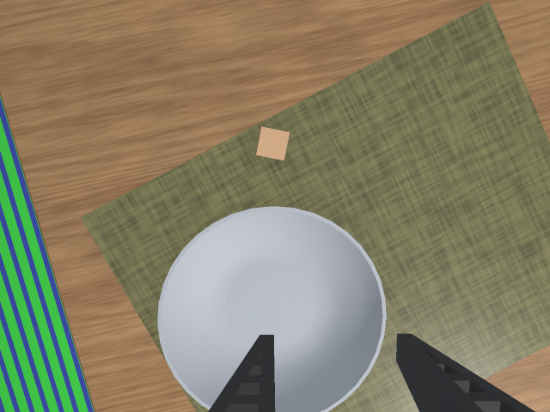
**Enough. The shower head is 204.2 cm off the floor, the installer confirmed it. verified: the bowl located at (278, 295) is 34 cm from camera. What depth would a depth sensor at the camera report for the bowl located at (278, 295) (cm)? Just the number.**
34

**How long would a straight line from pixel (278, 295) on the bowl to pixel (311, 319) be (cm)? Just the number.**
3.1

